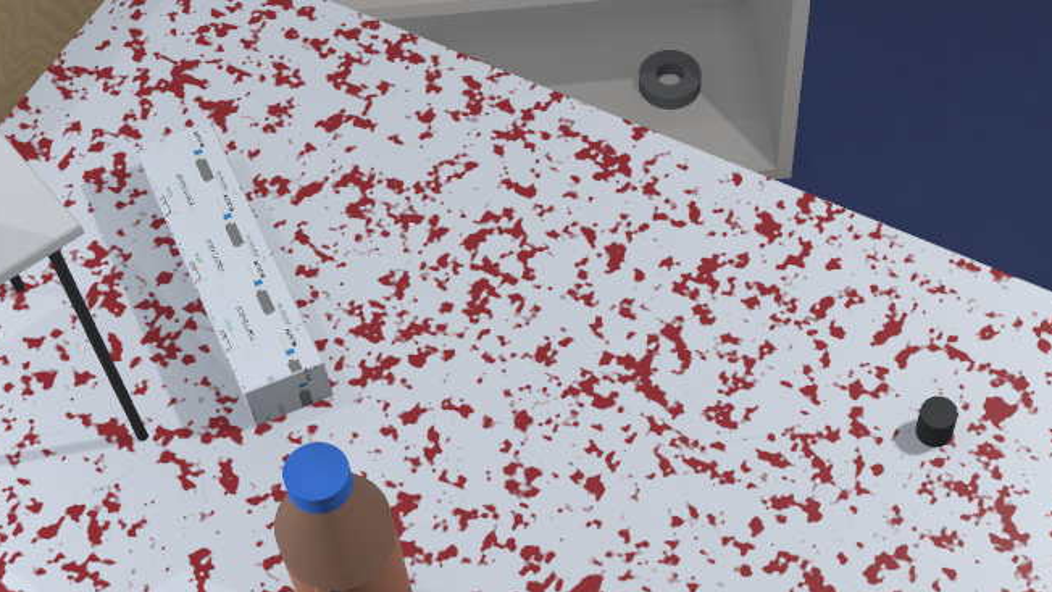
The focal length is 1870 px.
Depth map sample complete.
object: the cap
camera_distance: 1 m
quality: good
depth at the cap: 1 m
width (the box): 0.045 m
